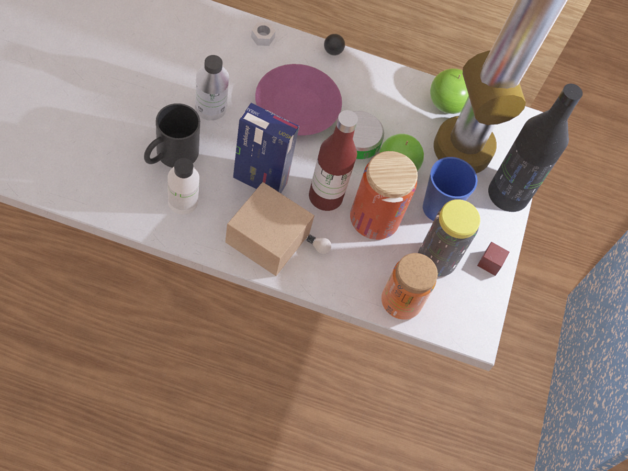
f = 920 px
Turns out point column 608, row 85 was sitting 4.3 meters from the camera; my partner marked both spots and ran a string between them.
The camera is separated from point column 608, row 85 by 4.3 meters.
